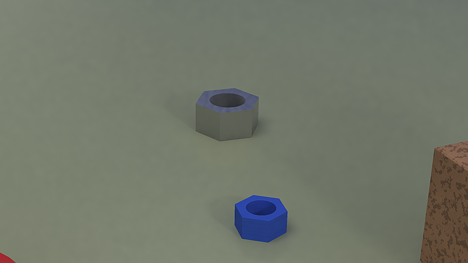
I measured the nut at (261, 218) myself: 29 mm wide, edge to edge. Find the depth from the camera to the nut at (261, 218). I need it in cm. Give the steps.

Actual size ≈ 2.9 cm (your figure)
Edges: (234, 218), (287, 218)
Size in pixels = 287 - 234 = 53 px
Focal length ≈ 900 px
Distance = focal length * actual size / size in pixels = 900 * 2.9 / 53 = 49.2 cm
